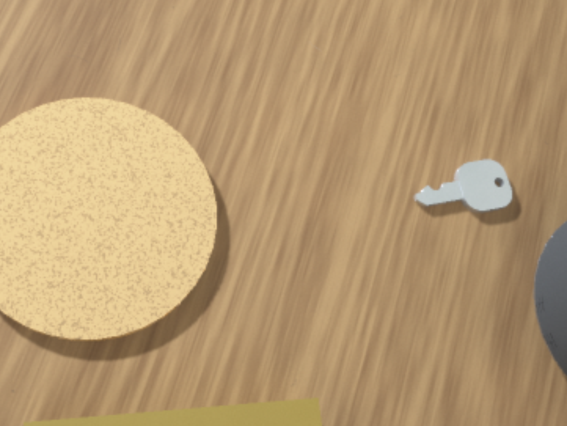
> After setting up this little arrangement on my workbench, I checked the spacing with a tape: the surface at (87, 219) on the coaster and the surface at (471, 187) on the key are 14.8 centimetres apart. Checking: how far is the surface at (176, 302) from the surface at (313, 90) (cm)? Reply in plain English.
I get 10.4 centimetres.
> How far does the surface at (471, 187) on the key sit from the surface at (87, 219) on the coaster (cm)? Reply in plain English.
I get 14.8 centimetres.
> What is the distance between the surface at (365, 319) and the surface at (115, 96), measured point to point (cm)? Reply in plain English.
Straight line: 12.6 centimetres.
